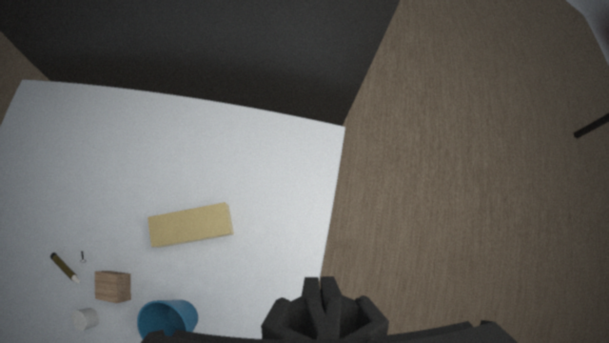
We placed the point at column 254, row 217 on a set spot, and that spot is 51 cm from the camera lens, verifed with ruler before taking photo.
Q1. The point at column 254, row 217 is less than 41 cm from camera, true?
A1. no

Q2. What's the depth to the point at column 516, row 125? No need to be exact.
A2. 185 cm

